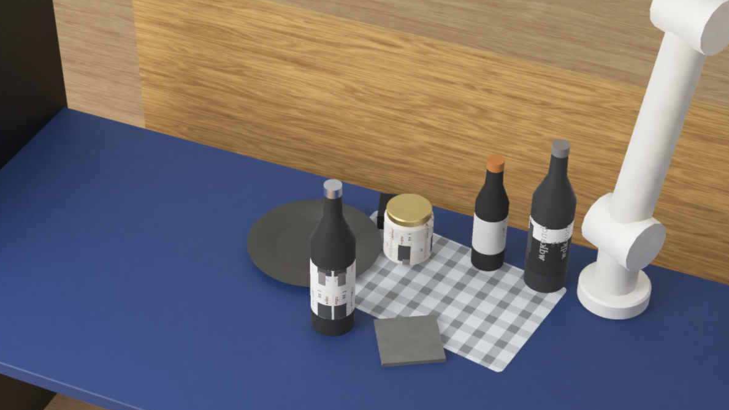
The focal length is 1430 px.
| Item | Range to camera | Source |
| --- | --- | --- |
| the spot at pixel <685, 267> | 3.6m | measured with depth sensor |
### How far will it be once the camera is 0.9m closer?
2.7m

